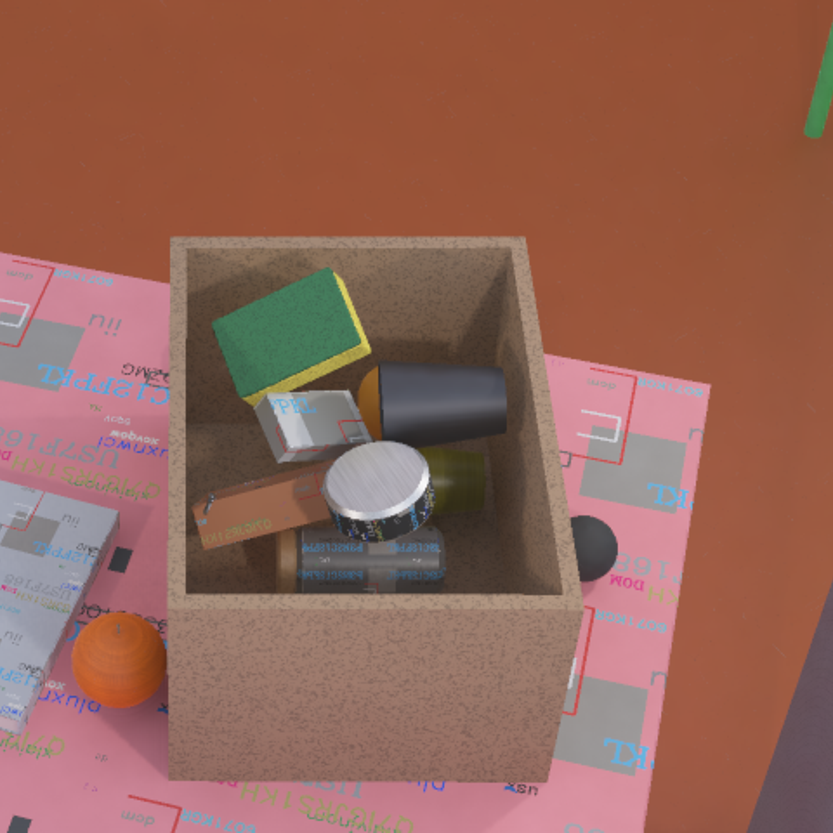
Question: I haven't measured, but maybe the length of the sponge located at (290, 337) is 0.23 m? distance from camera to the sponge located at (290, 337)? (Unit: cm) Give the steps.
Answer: Real size ≈ 11.2 cm
Endpoints: (228, 365), (353, 308)
Apparent size = √((353 − 228)² + (365 − 308)²) = 137 px
Focal length ≈ 2180 px
Distance from the camera = focal length × real size ÷ apparent size = 2180 × 11.2 ÷ 137 = 178.2 cm
